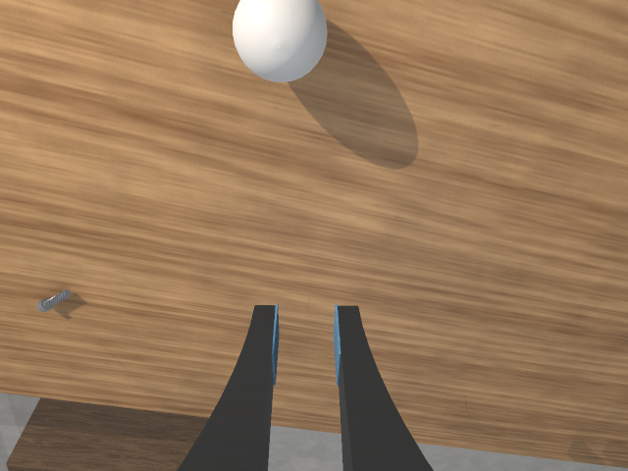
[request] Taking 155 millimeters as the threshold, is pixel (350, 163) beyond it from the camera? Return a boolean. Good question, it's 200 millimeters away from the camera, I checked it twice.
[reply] true
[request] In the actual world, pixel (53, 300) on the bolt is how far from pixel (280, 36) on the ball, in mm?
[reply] 200 millimeters
